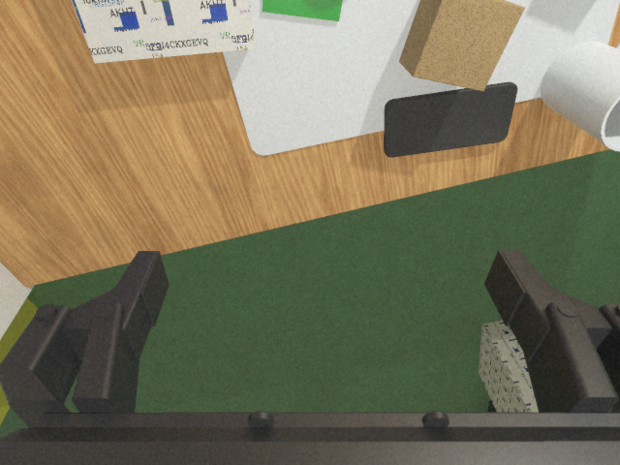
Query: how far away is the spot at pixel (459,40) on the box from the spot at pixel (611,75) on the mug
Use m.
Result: About 0.148m
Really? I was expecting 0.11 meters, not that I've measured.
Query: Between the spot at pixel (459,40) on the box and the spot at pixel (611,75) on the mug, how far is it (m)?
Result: About 0.148m
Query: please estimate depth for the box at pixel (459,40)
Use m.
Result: About 0.375m
